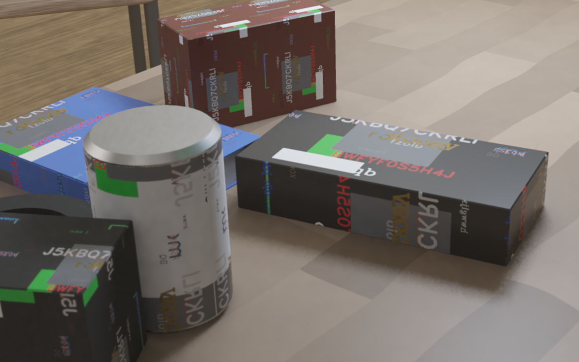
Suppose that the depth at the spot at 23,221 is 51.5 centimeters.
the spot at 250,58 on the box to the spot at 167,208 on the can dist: 30.5 centimeters
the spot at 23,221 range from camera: 51.5 centimeters
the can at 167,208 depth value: 51.4 centimeters
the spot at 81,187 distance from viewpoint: 67.3 centimeters
